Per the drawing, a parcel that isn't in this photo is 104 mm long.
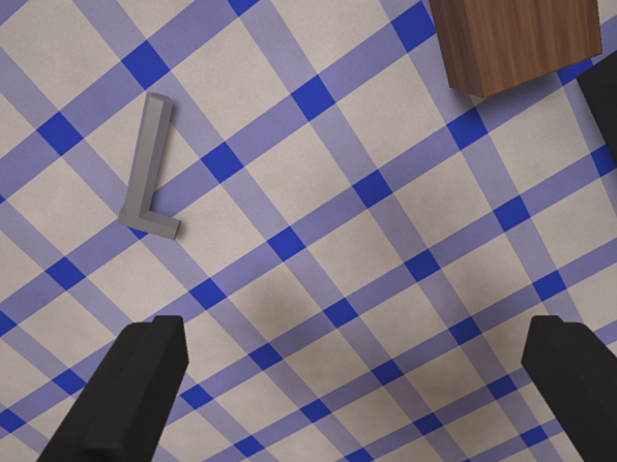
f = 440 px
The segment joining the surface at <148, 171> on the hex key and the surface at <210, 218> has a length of 32 mm.
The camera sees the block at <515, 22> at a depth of 129 mm.
